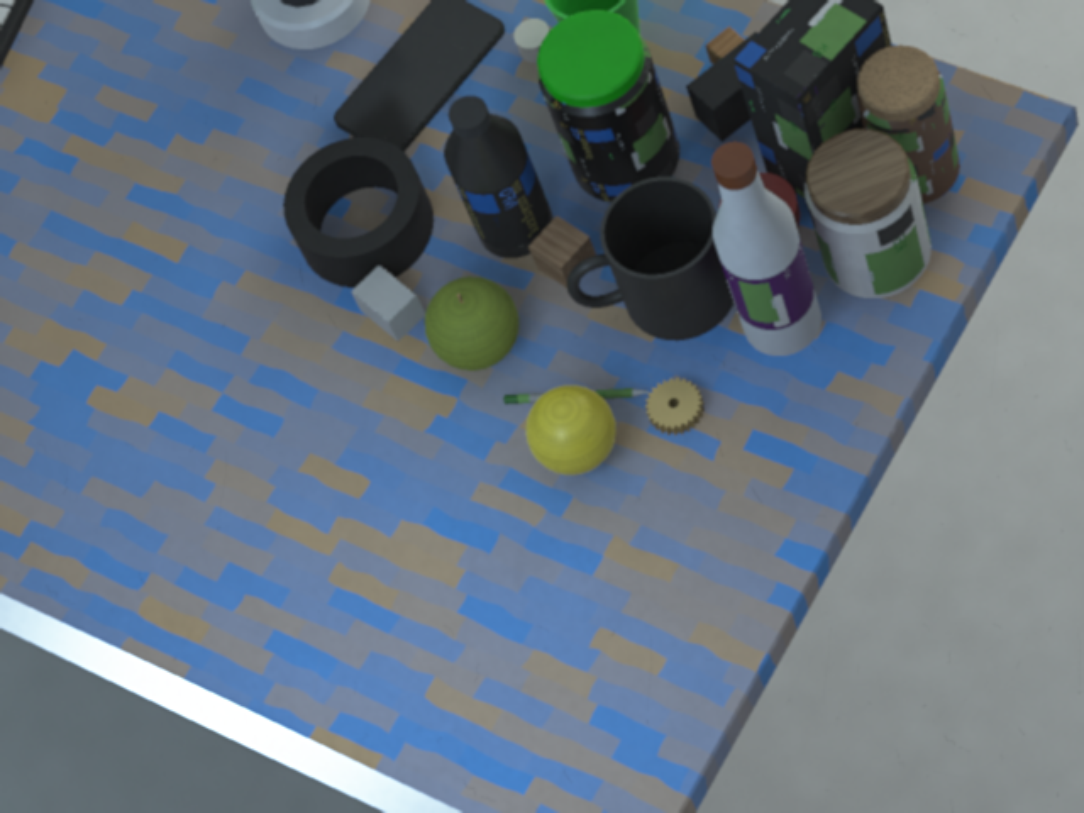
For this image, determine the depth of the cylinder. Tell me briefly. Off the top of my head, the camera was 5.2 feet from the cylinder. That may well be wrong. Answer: Close to 8.9 feet.
